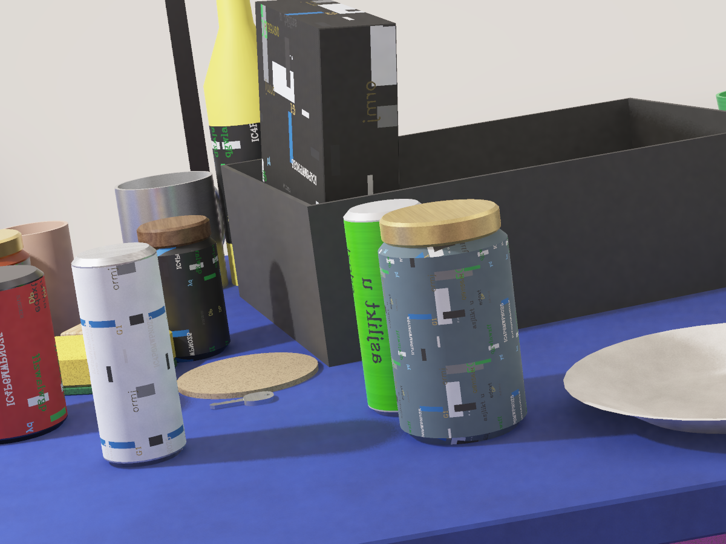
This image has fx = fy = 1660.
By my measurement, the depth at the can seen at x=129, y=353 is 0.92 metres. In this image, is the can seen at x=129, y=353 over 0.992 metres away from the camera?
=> No
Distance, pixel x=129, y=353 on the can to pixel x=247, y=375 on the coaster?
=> I get 0.179 metres.
